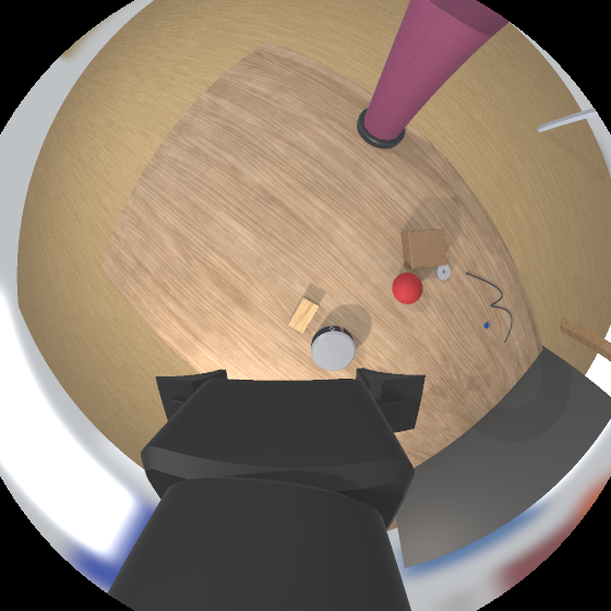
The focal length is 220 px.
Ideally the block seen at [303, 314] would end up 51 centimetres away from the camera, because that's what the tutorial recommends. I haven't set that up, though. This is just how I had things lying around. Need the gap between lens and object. ~39.4 centimetres
